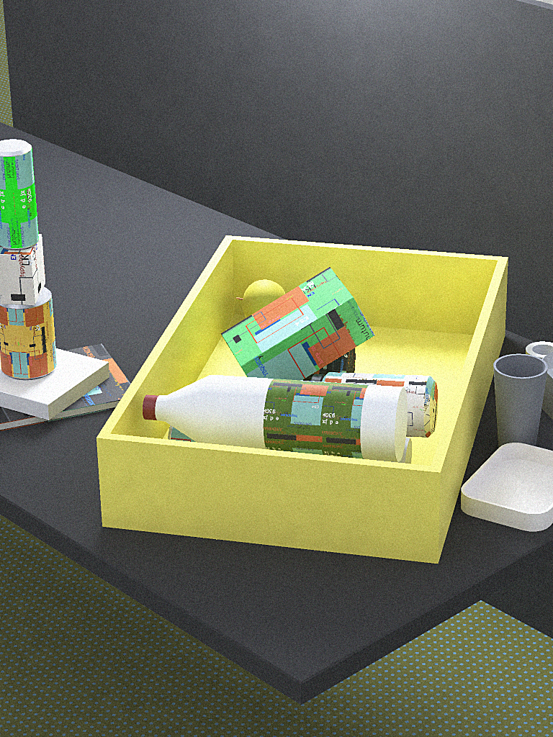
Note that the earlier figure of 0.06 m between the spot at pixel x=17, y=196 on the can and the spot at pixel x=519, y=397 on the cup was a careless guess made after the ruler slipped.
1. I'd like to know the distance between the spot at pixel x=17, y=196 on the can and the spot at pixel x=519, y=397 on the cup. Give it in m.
0.68 m
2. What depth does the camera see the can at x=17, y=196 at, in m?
2.48 m
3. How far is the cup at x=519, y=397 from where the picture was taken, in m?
2.42 m
